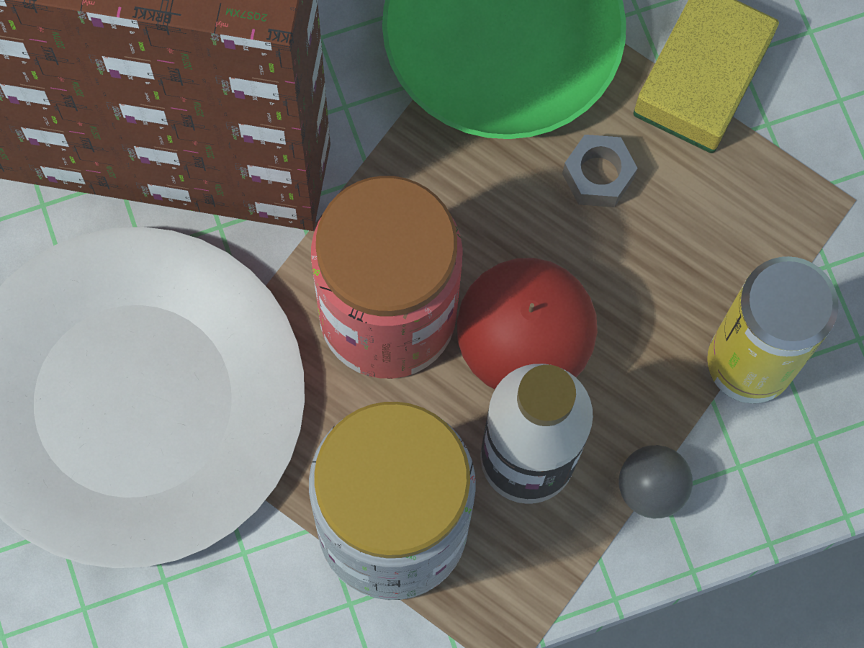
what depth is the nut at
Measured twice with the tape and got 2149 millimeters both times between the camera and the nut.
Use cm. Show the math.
Distance from the camera = 214.9 cm (as stated)
No estimate is needed, so the answer is 214.9 cm.
